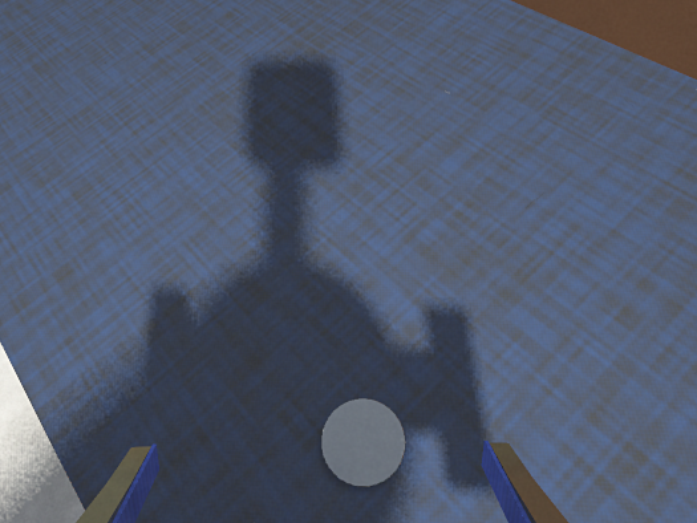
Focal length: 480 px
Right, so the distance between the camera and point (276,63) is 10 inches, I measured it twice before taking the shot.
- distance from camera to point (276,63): 10 inches
